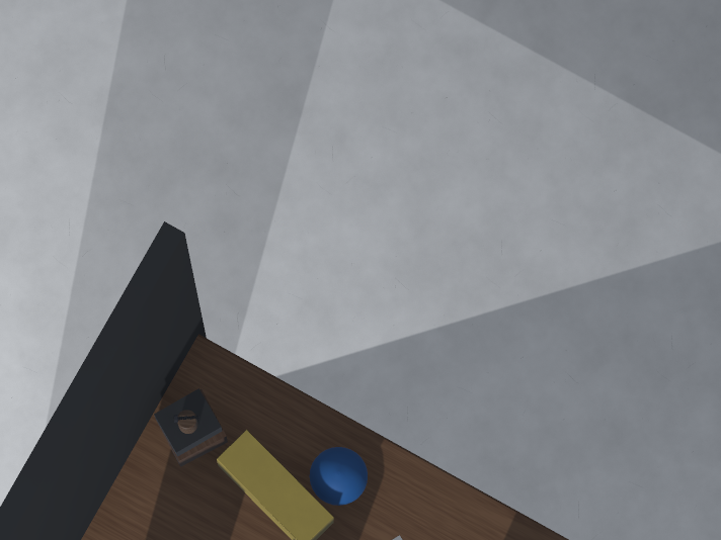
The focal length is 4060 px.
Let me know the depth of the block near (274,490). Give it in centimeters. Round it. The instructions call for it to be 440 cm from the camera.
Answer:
391 cm
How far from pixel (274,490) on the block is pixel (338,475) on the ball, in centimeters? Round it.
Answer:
6 cm
